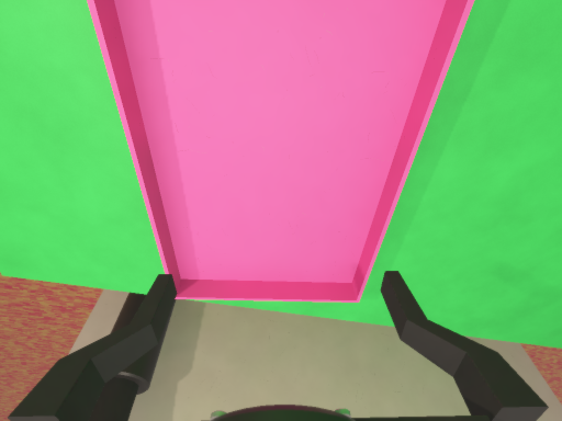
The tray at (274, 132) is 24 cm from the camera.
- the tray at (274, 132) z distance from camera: 24 cm
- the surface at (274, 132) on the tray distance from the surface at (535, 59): 19.7 cm
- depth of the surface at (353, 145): 24.9 cm
